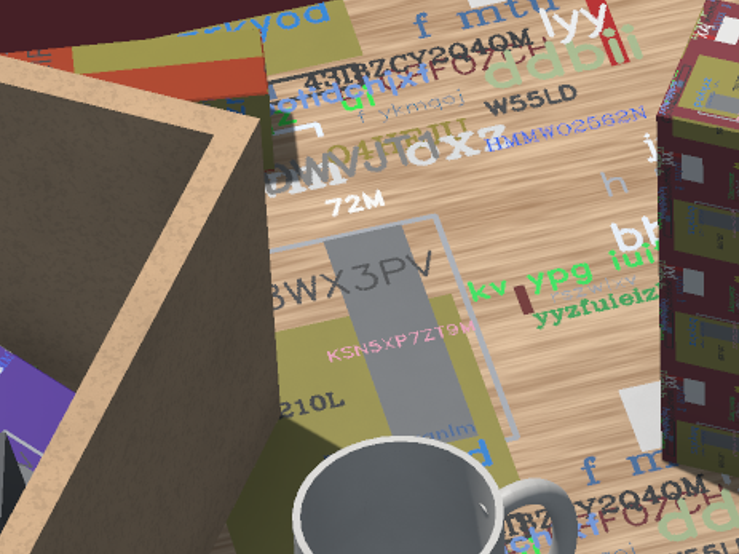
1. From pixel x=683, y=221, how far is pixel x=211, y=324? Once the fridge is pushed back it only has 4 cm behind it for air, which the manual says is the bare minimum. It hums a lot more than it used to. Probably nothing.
approx. 19 cm
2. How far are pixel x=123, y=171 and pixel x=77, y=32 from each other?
approx. 73 cm
